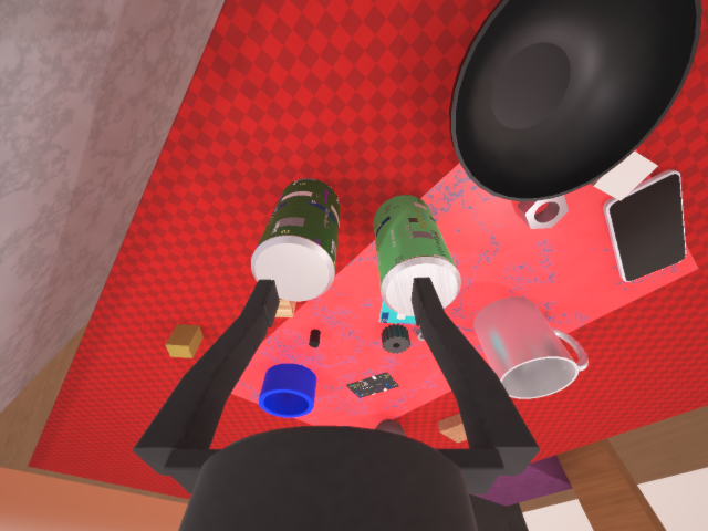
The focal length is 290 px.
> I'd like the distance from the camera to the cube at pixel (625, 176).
It's roughly 26.9 cm from the lens.
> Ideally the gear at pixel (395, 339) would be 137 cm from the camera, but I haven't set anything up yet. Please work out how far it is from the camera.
Maybe 42.9 cm.
